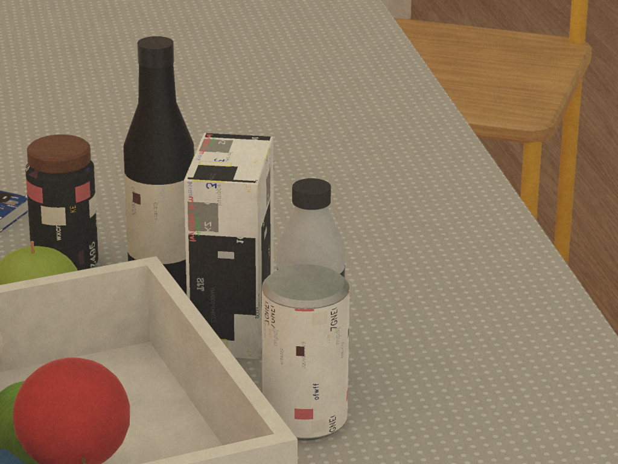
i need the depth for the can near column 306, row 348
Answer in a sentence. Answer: Measured from the camera, the can near column 306, row 348 is 1.41 m away.
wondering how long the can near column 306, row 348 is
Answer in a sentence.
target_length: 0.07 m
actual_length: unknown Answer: Along its longest axis, the can near column 306, row 348 measures 0.13 m.
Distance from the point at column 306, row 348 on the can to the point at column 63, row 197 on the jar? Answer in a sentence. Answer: The 3D distance between the point at column 63, row 197 on the jar and the point at column 306, row 348 on the can comes to 0.34 m.
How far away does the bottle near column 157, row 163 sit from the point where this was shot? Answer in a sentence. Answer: The distance between the lens and the bottle near column 157, row 163 is 1.59 m.
